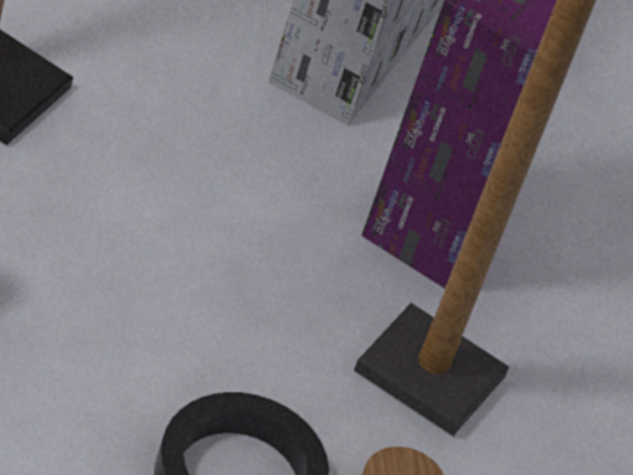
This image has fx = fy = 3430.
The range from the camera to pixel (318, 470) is 2.08 m.
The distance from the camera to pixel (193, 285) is 2.19 m.
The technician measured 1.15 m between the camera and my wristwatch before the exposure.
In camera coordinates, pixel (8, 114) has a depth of 2.23 m.
